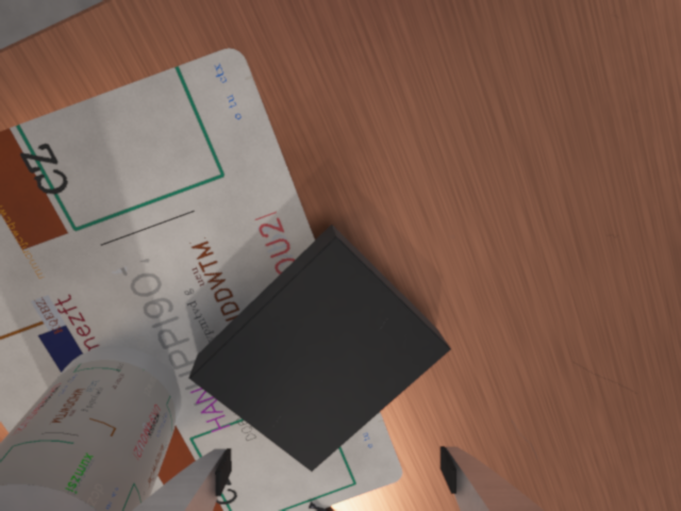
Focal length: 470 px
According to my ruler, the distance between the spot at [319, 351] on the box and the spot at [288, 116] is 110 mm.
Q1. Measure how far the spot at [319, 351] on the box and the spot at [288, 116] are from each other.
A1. I get 110 mm.

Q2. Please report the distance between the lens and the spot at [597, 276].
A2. 254 mm from the camera.

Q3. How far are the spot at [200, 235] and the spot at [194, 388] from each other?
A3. It comes to 83 mm.

